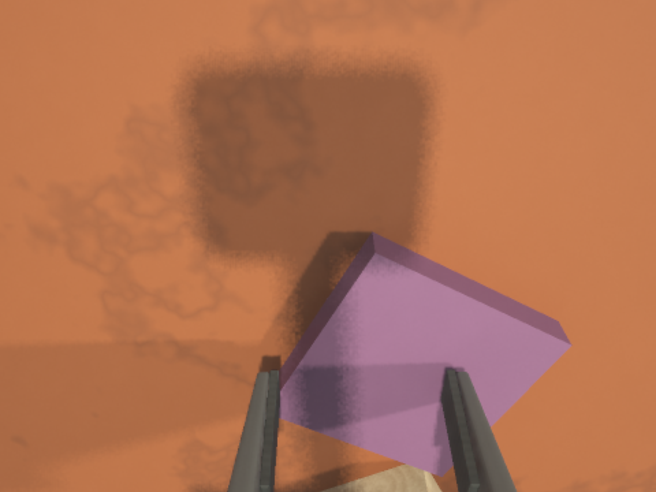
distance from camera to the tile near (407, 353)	14.1 centimetres
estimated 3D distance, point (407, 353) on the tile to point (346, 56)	7.2 centimetres
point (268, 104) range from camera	11.8 centimetres
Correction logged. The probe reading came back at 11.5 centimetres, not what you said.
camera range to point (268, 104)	11.5 centimetres
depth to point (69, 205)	12.6 centimetres
